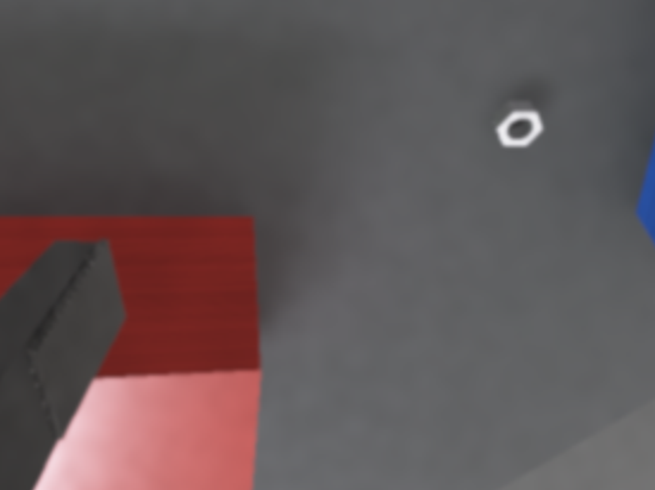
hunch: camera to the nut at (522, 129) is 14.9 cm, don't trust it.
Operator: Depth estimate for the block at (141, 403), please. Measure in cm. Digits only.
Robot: 15.6
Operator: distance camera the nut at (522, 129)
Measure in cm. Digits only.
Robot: 17
